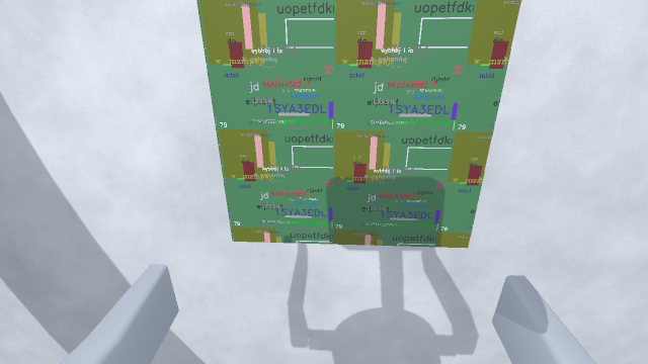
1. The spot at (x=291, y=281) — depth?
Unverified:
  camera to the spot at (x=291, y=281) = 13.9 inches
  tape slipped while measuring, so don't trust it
10.5 inches
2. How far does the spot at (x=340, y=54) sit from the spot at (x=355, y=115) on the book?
1.2 inches
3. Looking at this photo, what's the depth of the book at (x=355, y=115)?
6.8 inches
